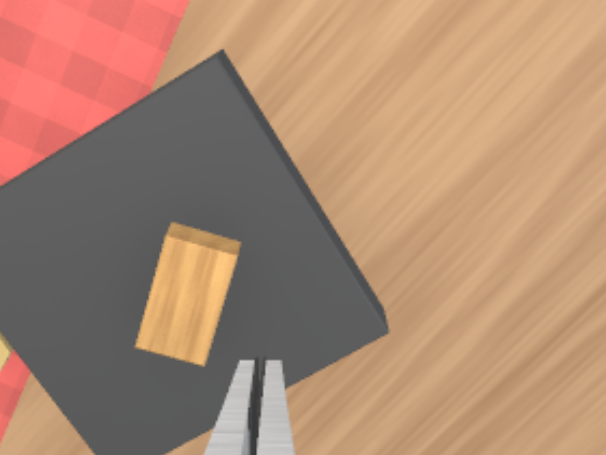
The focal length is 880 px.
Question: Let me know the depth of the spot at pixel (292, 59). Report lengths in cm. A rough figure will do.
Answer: 32 cm

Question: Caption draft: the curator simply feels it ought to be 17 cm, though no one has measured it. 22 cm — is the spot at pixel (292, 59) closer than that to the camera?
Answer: No

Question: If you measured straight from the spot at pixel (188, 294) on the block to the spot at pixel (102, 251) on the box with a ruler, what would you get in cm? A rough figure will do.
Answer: 4 cm

